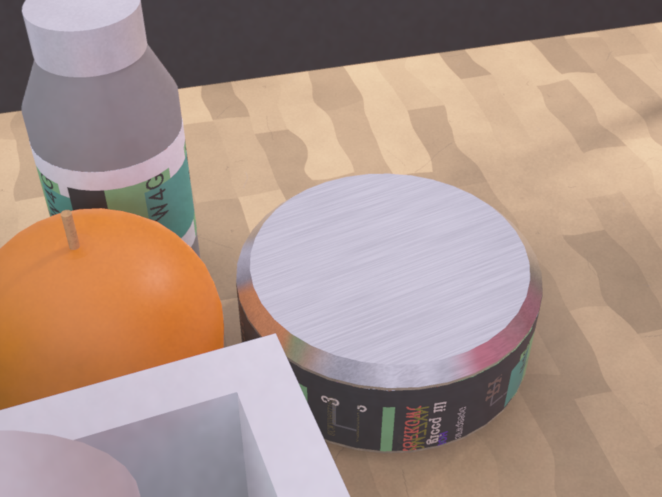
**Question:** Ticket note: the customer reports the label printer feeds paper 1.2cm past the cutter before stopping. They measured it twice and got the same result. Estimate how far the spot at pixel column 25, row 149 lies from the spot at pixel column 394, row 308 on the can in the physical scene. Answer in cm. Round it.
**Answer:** approx. 18cm

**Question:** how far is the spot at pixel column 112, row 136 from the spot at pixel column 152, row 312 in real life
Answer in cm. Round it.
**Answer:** approx. 5cm

